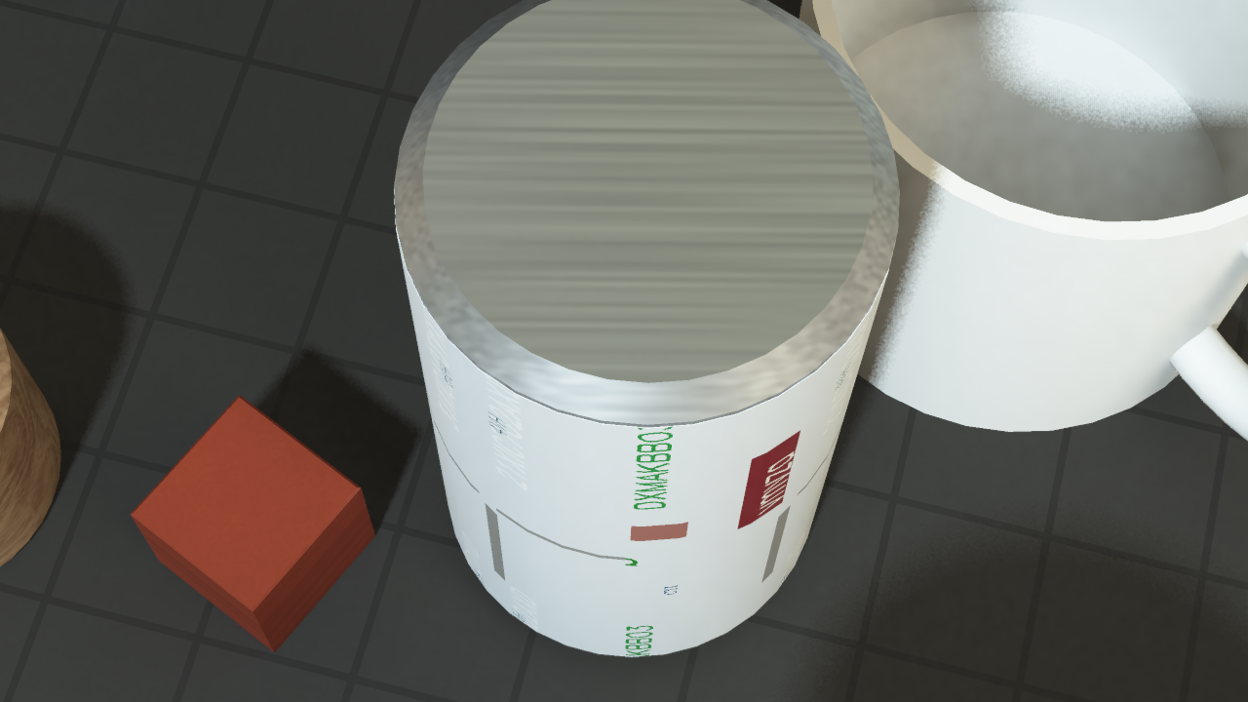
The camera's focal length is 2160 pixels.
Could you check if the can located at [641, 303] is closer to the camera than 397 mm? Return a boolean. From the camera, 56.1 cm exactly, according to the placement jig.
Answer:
False.
